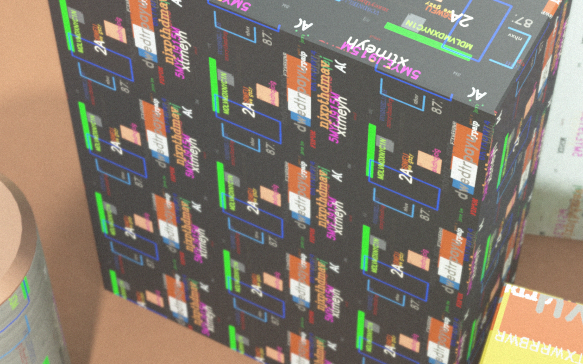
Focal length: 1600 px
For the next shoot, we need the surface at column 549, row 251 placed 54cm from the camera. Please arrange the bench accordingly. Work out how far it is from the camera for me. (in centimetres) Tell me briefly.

It's 64cm away.

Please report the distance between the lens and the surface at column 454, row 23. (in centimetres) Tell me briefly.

I'd estimate 44cm.

